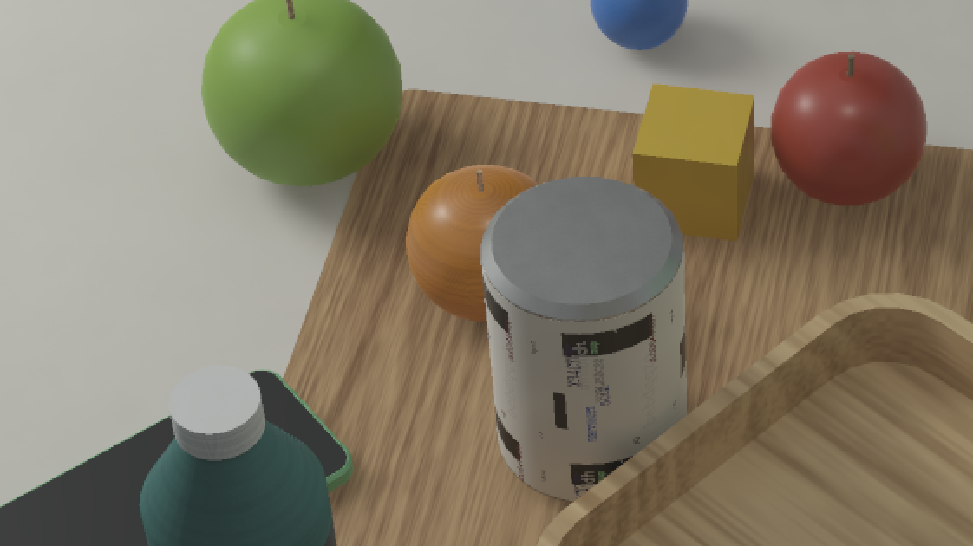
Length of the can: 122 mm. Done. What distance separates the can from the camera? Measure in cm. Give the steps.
Actual size ≈ 12.2 cm (your figure)
Opposite edges: (575, 176), (602, 479)
Apparent size = sqrt((602 - 575)^2 + (479 - 176)^2) = 304 px
Focal length ≈ 2940 px
Distance = focal length * actual size / apparent size = 2940 * 12.2 / 304 = 118.0 cm
